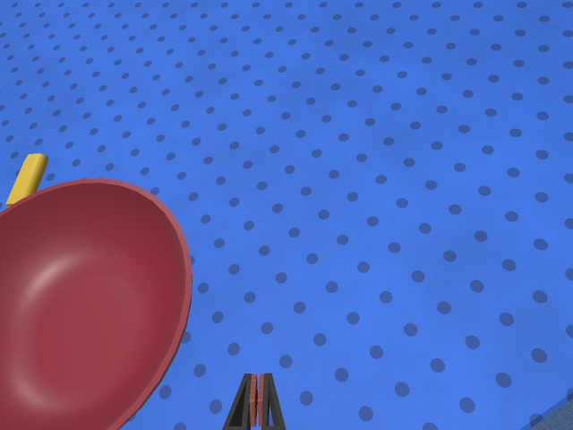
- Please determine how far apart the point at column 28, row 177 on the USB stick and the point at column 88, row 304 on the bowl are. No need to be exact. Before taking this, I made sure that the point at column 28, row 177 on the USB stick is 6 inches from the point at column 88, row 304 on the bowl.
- Taking depth into account, the point at column 28, row 177 on the USB stick and the point at column 88, row 304 on the bowl are 6 inches apart.
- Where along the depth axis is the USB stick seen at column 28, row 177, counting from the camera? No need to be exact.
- The depth of the USB stick seen at column 28, row 177 is 17 inches.
